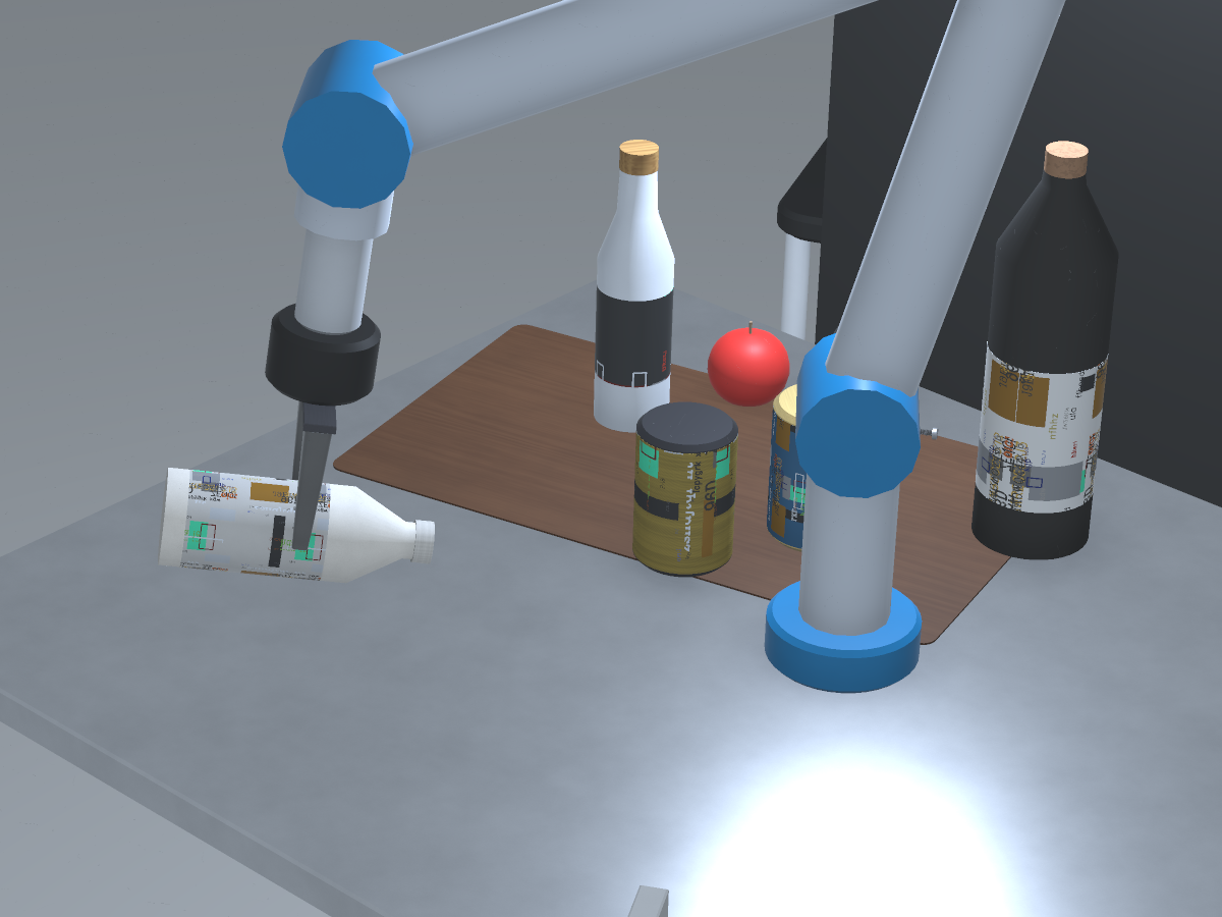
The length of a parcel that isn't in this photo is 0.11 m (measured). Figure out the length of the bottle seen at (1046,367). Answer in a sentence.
The longest visible dimension of the bottle seen at (1046,367) is 0.32 m.
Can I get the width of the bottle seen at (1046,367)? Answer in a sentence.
The physical width of the bottle seen at (1046,367) comes out to 0.09 m.
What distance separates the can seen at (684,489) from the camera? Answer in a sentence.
The depth of the can seen at (684,489) is 2.39 m.
